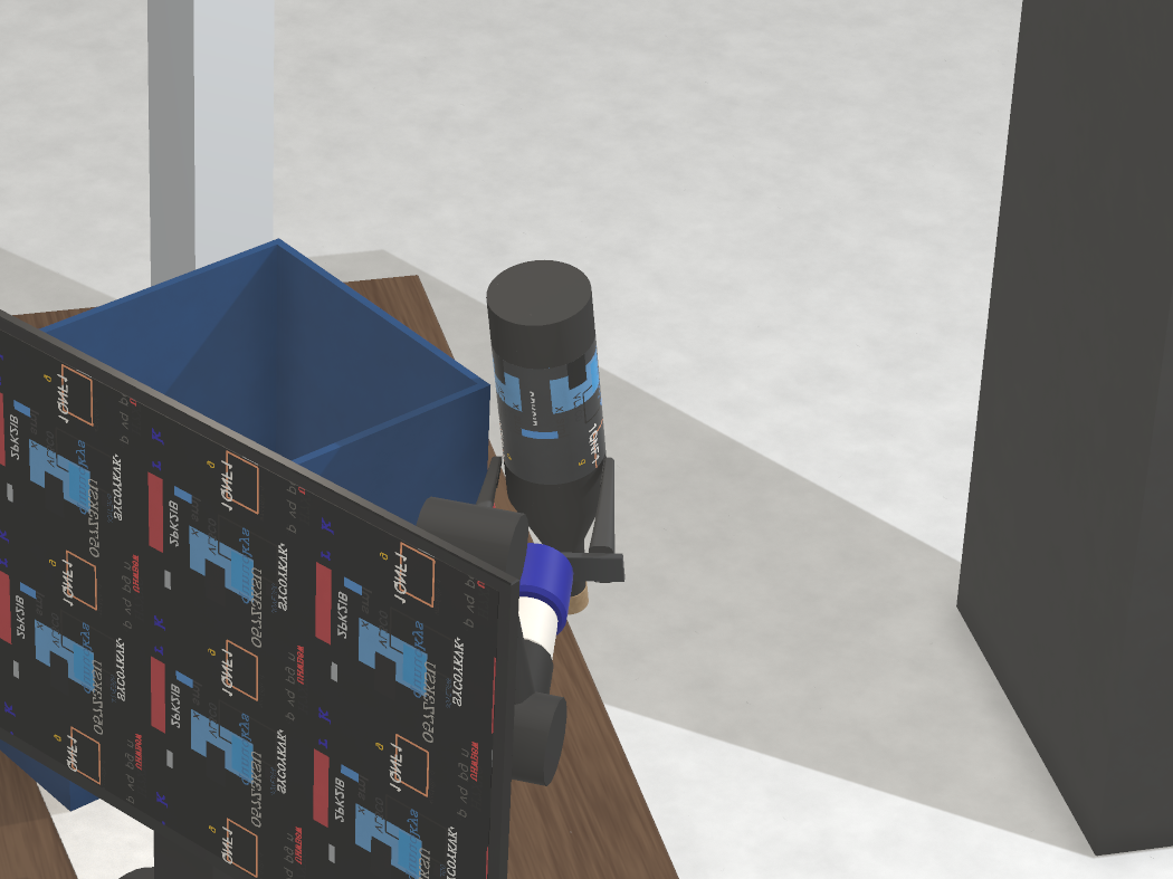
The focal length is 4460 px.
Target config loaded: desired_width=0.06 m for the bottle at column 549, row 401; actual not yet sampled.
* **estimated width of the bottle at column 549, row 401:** 0.07 m
